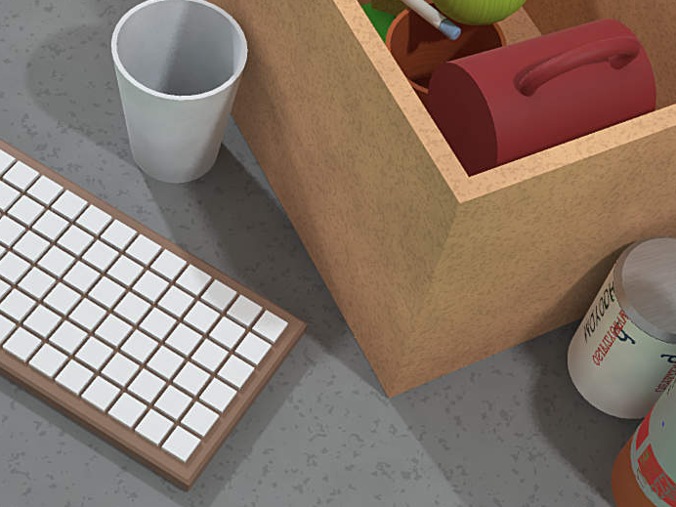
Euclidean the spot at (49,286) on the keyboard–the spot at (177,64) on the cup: 172 millimeters.
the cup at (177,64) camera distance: 913 millimeters.
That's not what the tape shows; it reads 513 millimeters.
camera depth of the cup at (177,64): 513 millimeters.
